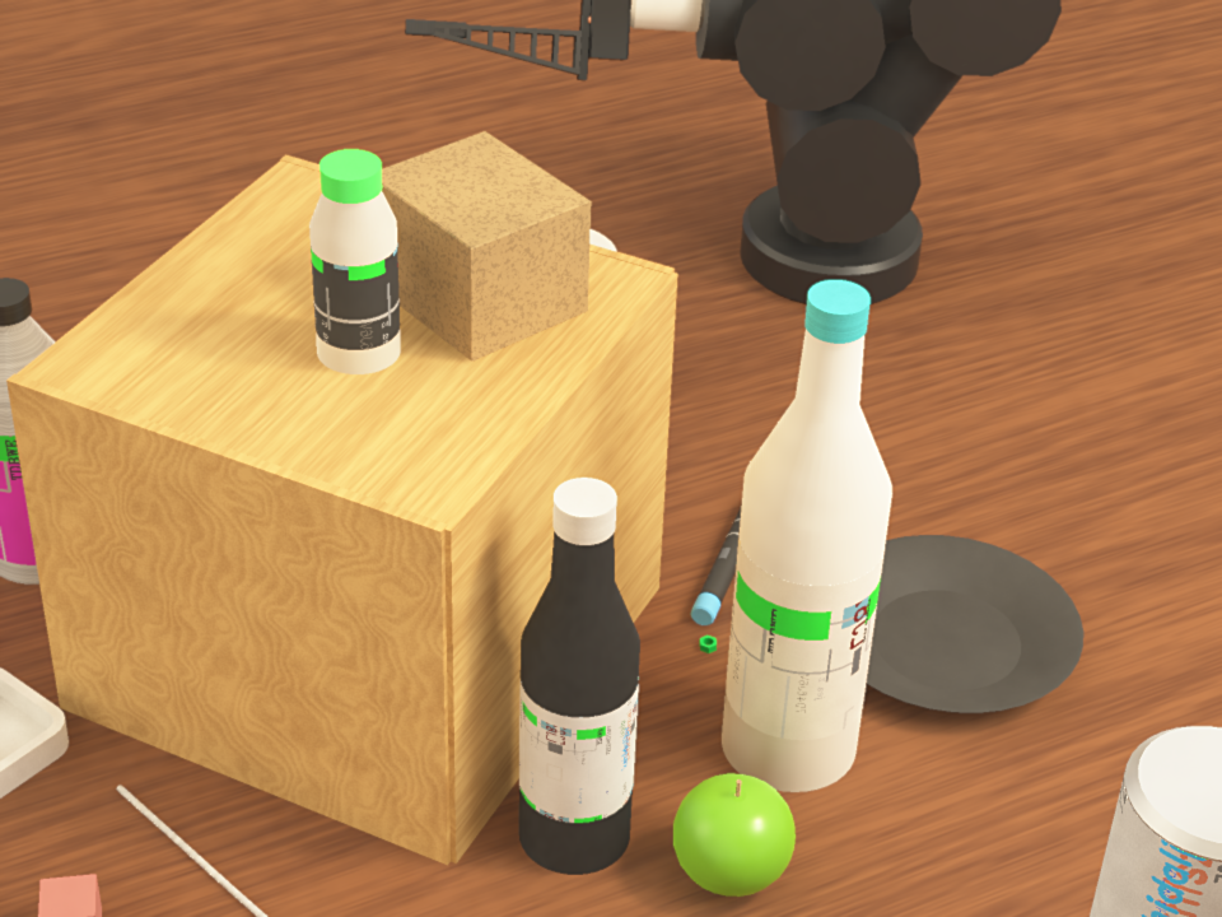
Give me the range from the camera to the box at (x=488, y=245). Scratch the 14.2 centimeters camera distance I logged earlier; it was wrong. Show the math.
Physical size ~ 10.8 cm
Endpoints: (398, 275), (589, 205)
Size in the image = sqrt((589 - 398)**2 + (275 - 205)**2) = 203 px
Focal length ~ 2240 px
Depth = focal length * physical size / size in the image = 2240 * 10.8 / 203 = 119.2 cm
